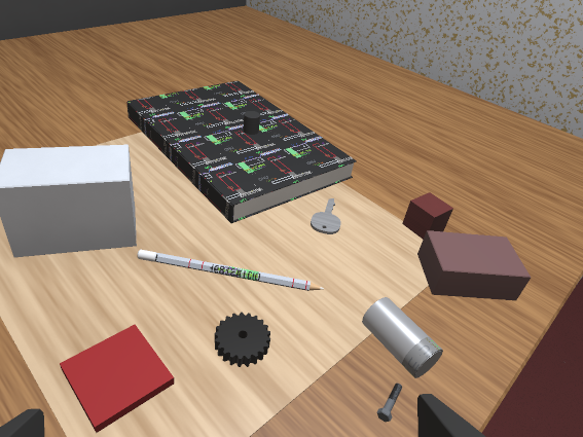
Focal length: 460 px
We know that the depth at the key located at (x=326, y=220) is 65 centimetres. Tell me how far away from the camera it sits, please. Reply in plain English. That's given as 65 centimetres.
